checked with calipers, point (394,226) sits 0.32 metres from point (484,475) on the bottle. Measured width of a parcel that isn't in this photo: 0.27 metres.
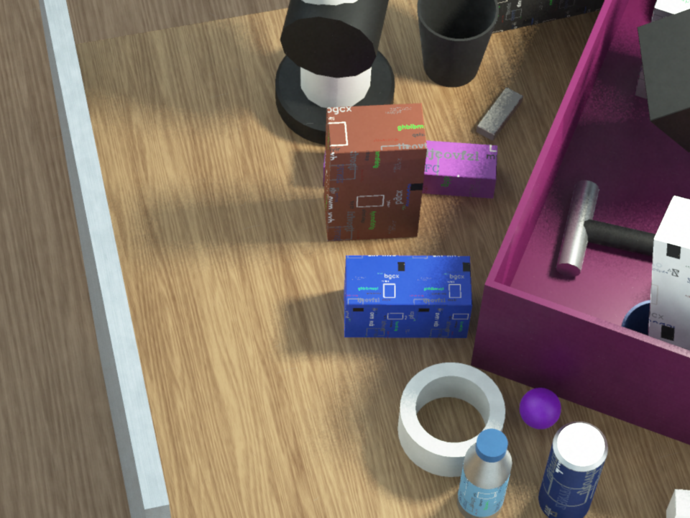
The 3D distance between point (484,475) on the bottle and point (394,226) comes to 0.32 metres.
